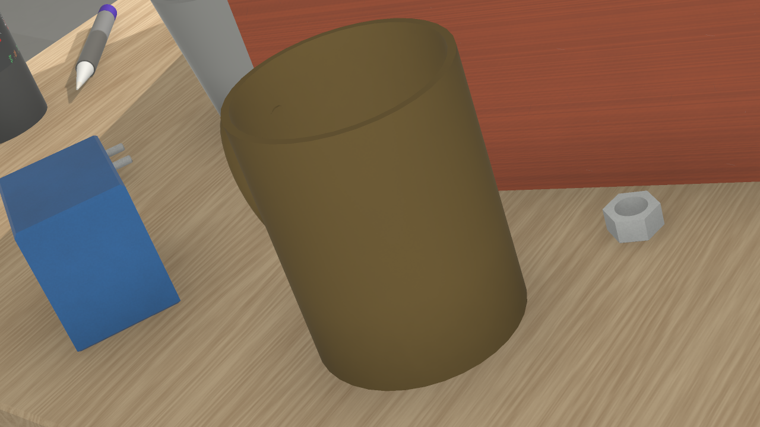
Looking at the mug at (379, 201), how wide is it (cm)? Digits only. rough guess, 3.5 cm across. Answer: 8
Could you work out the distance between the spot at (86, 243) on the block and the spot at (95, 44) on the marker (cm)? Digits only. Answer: 33.6
